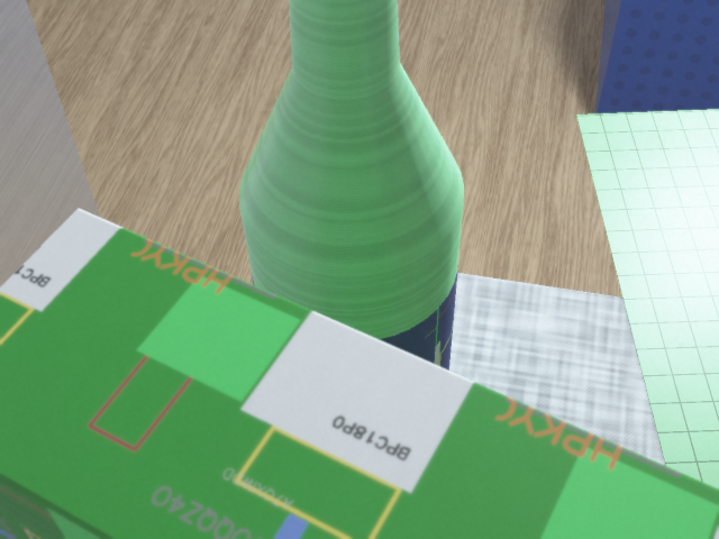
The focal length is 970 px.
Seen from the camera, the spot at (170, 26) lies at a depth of 210 cm.
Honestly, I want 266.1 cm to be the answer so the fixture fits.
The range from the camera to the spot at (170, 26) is 210 cm.
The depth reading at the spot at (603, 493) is 14.6 cm.
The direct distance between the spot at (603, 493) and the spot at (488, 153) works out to 171.3 cm.
